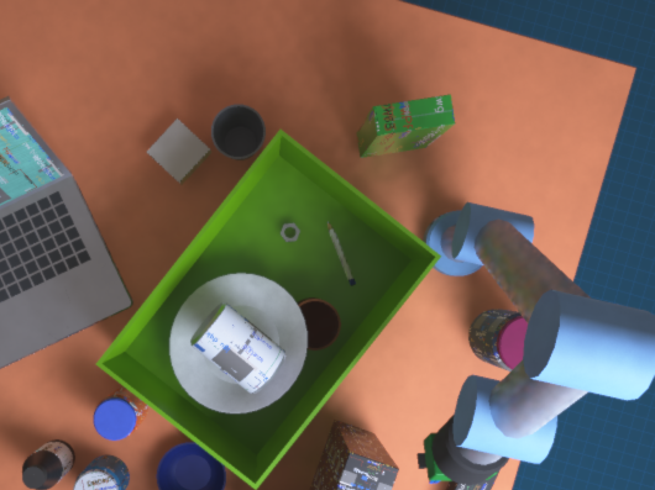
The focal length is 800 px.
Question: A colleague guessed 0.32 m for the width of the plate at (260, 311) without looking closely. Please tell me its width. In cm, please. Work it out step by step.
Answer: Depth ~ 110.6 cm
Edges: (188, 393), (287, 294)
Size in pixels = sqrt((287 - 188)**2 + (393 - 294)**2) = 140 px
Physical size = depth * size in pixels / focal length = 110.6 * 140 / 800 = 19.4 cm
